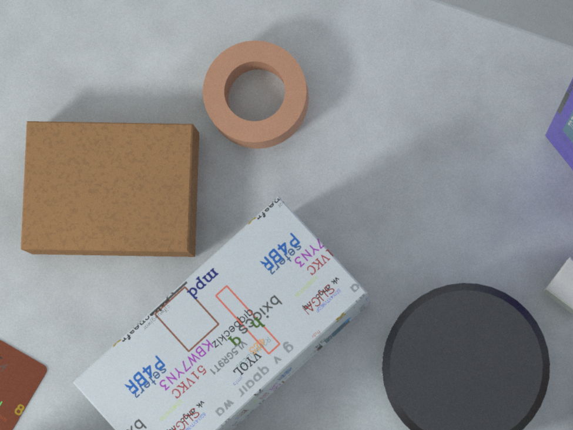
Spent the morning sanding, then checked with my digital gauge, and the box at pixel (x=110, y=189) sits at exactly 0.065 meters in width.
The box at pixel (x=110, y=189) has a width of 0.065 meters.
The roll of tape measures 0.04 meters across.
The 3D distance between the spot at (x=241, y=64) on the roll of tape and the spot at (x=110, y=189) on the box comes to 0.069 meters.
